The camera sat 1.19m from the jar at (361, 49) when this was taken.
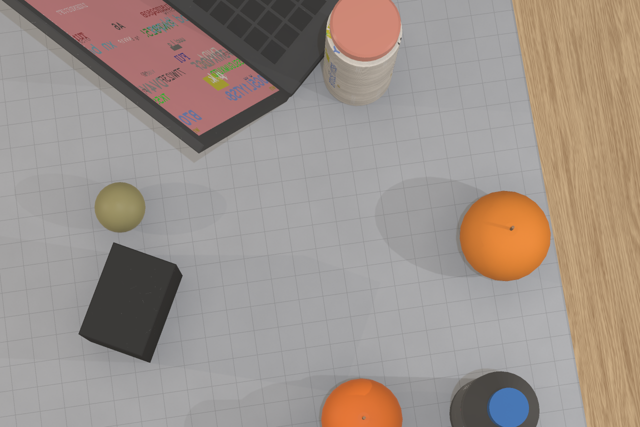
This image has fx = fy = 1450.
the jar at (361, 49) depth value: 1.19m
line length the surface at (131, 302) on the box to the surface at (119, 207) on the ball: 0.09m
